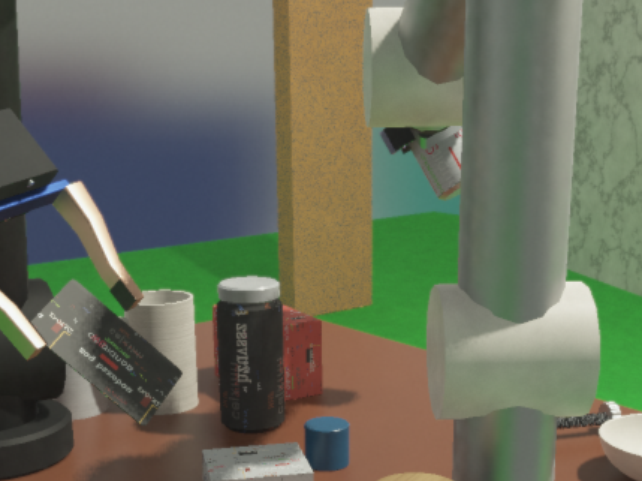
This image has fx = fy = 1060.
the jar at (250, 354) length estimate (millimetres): 143
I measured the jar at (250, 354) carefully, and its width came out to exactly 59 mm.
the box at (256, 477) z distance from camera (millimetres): 820
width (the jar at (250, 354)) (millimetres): 59
